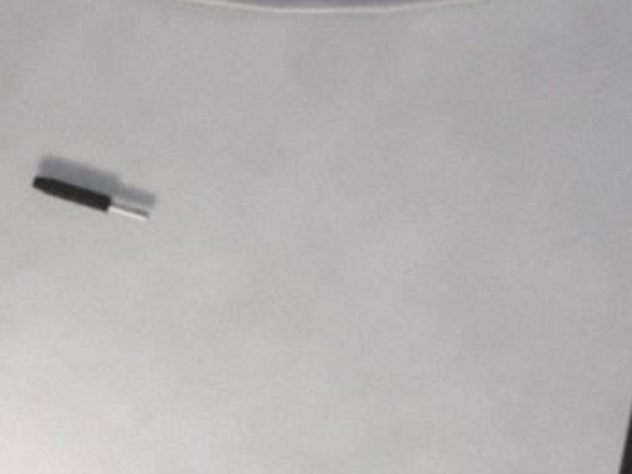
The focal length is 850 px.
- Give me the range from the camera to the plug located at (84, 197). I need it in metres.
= 0.381
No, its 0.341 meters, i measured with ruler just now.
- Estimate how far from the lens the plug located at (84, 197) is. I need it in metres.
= 0.341
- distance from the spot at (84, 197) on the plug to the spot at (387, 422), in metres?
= 0.177
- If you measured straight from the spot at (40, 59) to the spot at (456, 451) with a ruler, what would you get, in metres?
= 0.261
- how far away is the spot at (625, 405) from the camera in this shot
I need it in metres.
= 0.401
